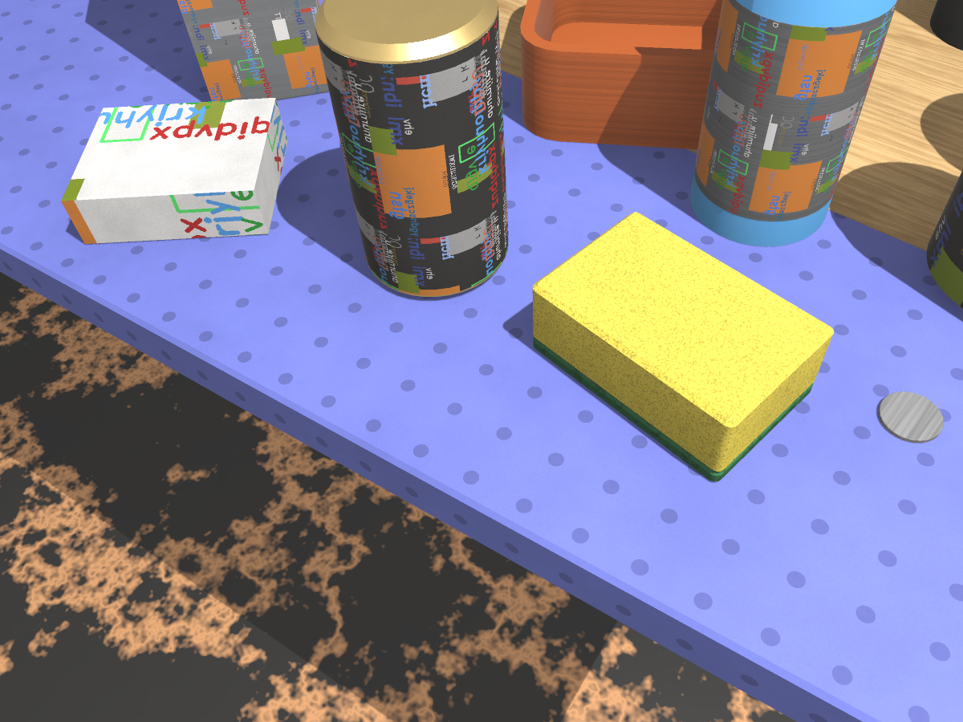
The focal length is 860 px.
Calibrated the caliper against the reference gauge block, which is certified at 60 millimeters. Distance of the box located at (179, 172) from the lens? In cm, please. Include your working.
Physical size ≈ 9.7 cm
Endpoints: (72, 176), (282, 165)
Apparent size = √((282 − 72)² + (176 − 165)²) = 210 px
Depth = focal length × physical size / apparent size = 860 × 9.7 / 210 = 39.7 cm
